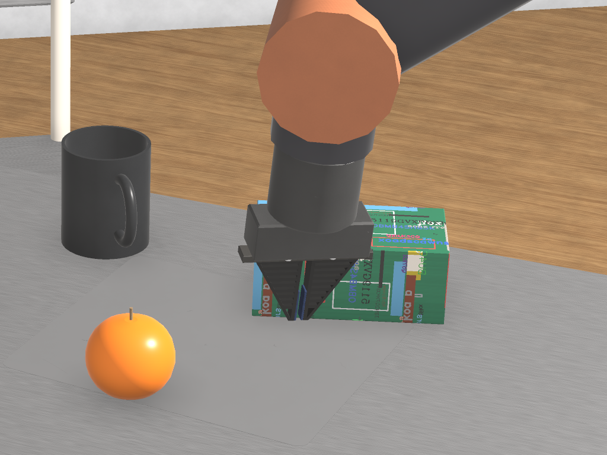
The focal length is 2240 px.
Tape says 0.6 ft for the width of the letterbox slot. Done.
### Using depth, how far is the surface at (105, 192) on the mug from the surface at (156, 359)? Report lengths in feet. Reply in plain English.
Measured point to point, the surface at (105, 192) on the mug and the surface at (156, 359) are 0.9 ft apart.

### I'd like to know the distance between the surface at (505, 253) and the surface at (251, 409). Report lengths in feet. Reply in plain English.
The straight-line distance between the surface at (505, 253) and the surface at (251, 409) is 7.6 ft.

